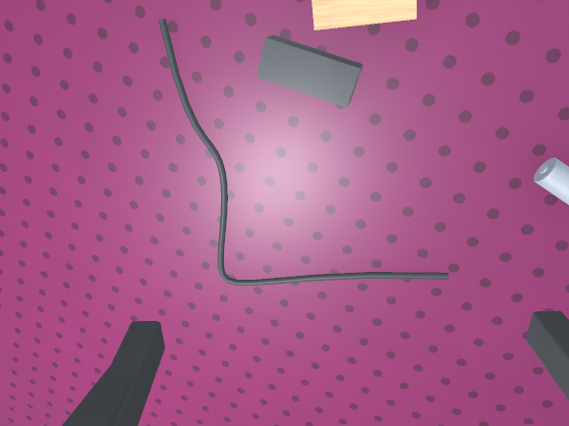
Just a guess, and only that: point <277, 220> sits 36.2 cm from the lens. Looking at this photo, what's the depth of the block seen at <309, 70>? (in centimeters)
32.4 cm
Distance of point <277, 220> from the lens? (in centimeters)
40.8 cm
